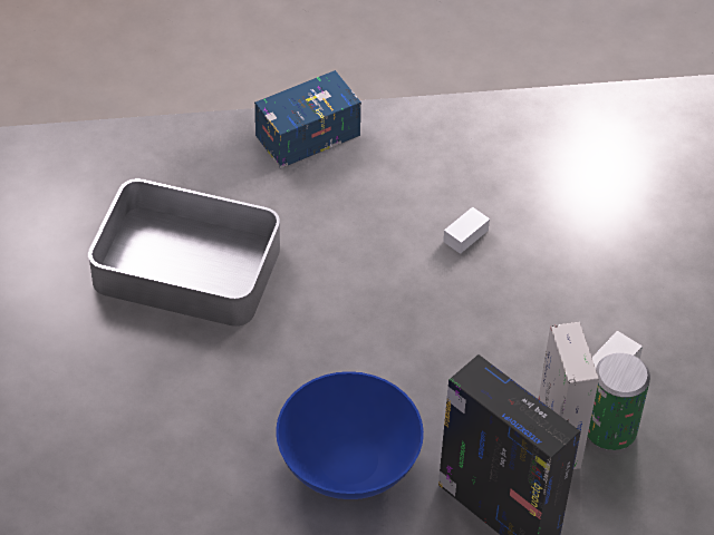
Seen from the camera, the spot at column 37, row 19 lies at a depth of 373 cm.
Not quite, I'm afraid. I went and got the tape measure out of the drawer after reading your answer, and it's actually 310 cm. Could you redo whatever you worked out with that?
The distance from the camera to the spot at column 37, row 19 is 310 cm.
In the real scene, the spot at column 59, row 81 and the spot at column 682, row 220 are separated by 122 cm, point to point.
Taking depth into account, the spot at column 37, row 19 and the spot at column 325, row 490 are 148 cm apart.
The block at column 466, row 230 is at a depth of 211 cm.
